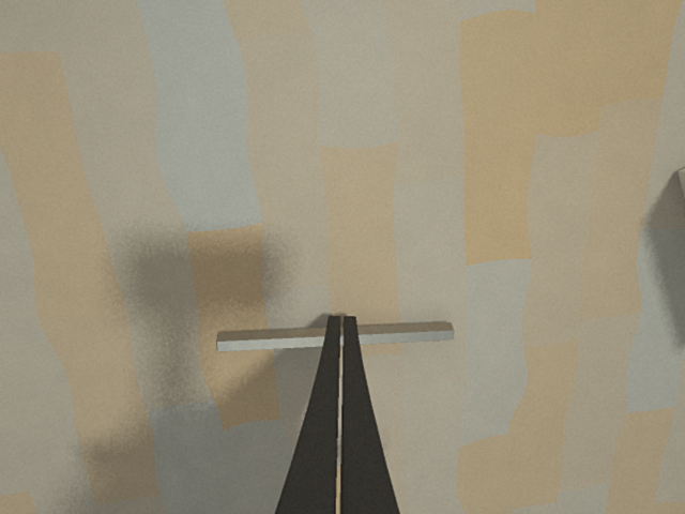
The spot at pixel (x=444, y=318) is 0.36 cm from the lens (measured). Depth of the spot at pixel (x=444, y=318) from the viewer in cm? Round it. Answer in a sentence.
0.36 cm can't be right. It looks like about 14 cm.
